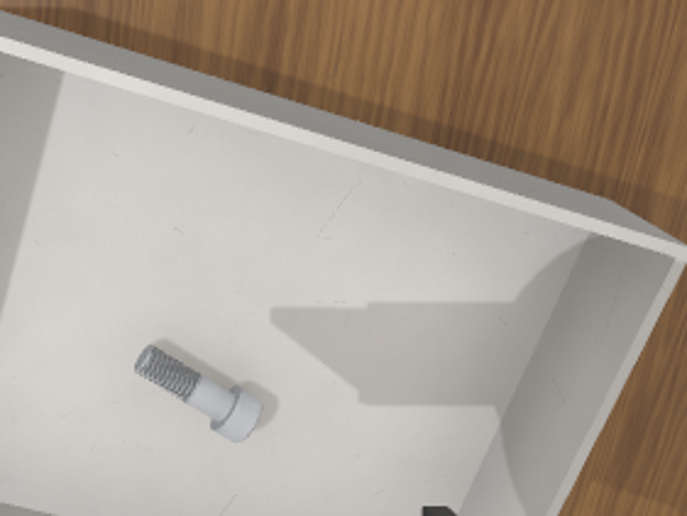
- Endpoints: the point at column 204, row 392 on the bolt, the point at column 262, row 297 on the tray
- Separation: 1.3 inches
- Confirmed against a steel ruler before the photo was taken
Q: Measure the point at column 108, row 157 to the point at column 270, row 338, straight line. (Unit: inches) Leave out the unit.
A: 2.9
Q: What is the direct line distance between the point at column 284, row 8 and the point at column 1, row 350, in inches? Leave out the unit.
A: 5
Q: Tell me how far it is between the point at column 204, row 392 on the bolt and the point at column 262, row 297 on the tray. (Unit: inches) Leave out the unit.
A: 1.3
